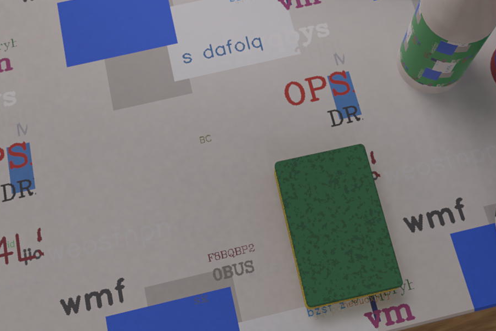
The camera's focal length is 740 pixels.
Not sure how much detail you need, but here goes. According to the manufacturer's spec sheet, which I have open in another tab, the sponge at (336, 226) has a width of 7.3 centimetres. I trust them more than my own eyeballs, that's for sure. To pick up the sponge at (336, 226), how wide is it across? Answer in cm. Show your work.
Real size ≈ 7.3 cm (given)
Answer: 7.3 cm
